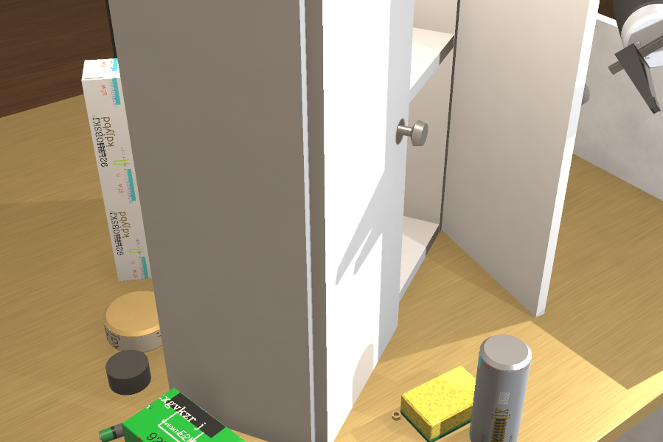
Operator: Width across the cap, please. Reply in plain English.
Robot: I'd say 1.8 in.
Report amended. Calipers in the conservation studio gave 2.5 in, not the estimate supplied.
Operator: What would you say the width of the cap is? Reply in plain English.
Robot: 2.5 in wide.
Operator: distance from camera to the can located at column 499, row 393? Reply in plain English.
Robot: 48.5 in.
